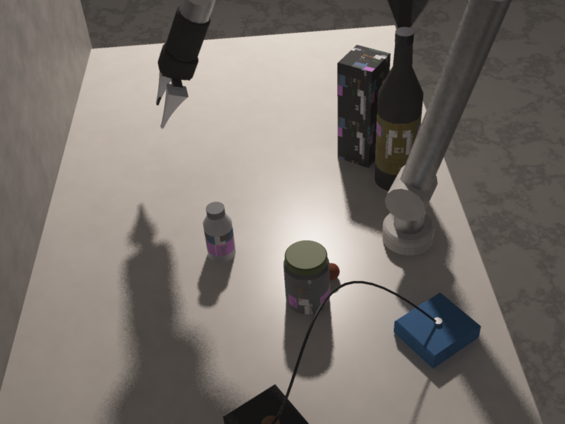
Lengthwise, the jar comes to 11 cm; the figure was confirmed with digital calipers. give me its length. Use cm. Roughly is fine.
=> 11 cm
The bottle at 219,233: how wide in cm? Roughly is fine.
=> 4 cm
